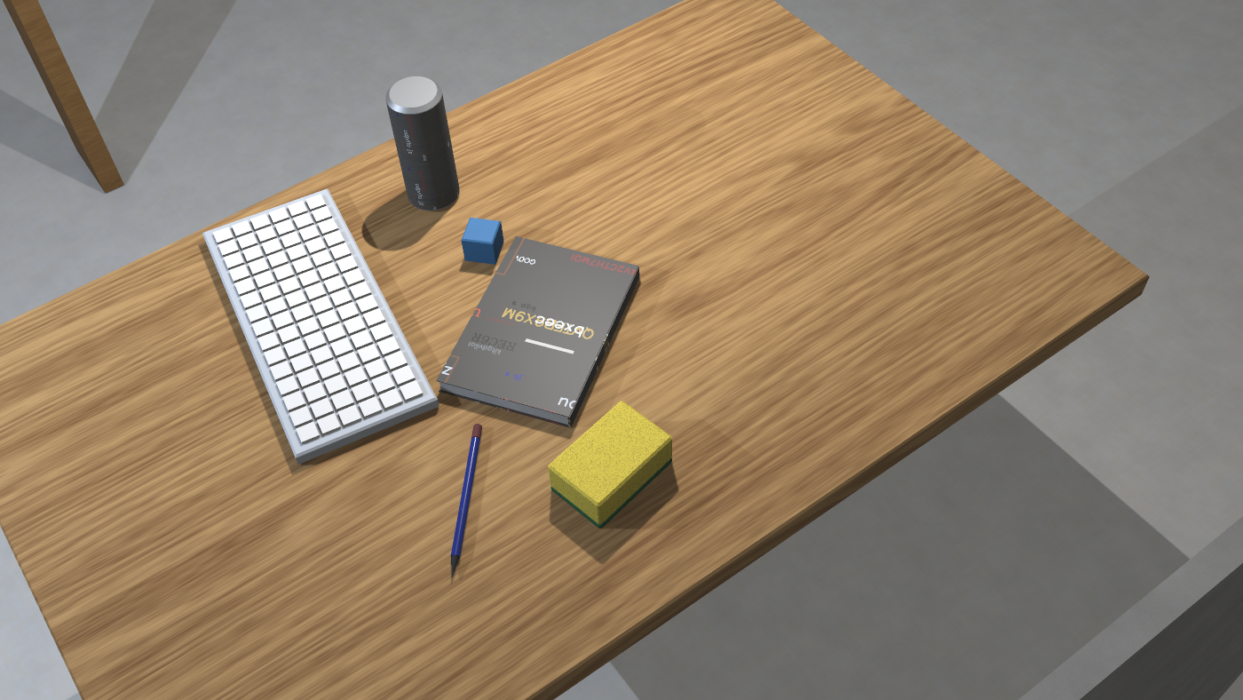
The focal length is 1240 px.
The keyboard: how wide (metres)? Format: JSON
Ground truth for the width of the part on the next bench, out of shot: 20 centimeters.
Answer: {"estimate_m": 0.128}
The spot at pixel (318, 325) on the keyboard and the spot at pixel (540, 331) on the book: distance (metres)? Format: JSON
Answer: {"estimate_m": 0.206}
